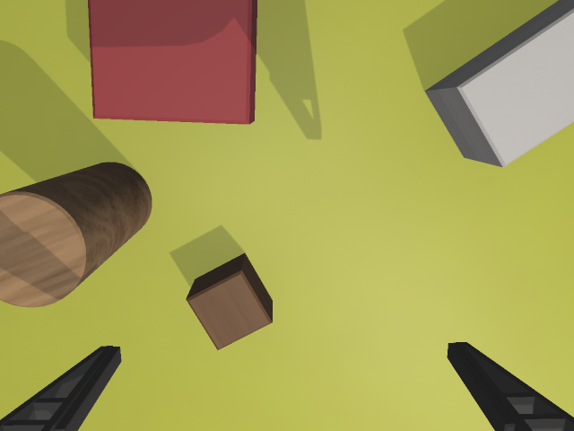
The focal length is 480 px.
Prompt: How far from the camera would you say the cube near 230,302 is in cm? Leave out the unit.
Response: 22.1

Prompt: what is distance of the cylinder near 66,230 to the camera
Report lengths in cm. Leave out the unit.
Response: 15.2

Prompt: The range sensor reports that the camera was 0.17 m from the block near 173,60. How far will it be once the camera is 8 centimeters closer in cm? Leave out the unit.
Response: 9

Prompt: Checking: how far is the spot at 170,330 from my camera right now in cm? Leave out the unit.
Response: 25.3

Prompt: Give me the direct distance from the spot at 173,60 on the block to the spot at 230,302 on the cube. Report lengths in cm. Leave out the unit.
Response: 10.7

